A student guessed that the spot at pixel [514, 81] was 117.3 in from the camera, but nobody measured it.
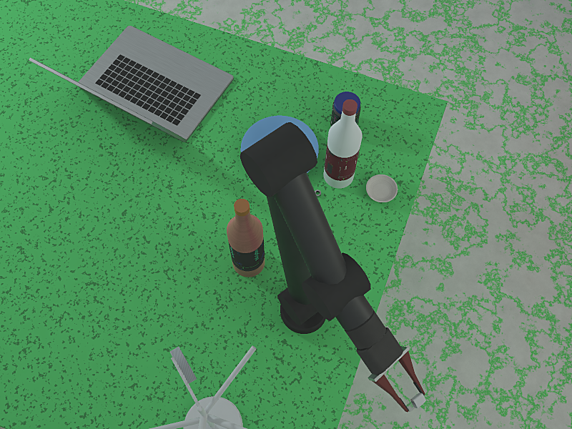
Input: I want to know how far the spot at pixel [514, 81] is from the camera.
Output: 102.6 in
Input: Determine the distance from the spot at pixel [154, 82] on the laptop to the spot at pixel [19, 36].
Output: 16.8 in
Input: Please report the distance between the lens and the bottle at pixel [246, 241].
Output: 52.2 in
